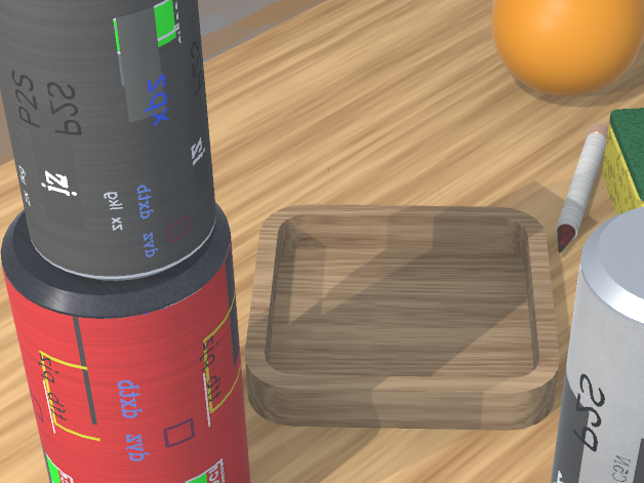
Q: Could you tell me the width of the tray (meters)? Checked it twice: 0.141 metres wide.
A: 0.141 metres.
